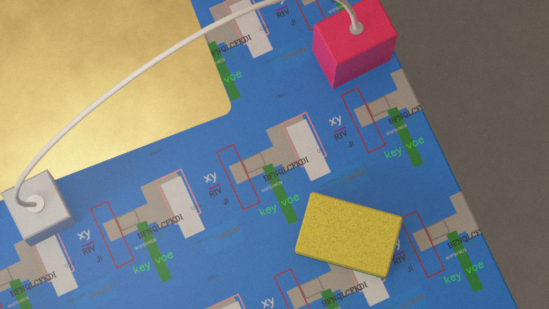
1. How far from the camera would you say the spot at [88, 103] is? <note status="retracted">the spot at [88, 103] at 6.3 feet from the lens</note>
7.7 feet
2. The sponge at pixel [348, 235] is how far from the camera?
7.5 feet
